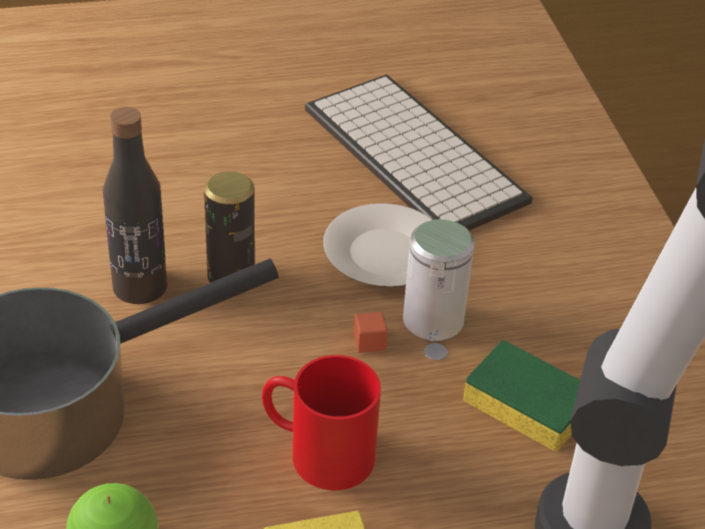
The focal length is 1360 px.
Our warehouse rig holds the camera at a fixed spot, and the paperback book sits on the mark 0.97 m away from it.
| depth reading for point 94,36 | 1.9 m |
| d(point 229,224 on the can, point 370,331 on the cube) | 0.2 m |
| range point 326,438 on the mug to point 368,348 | 0.2 m |
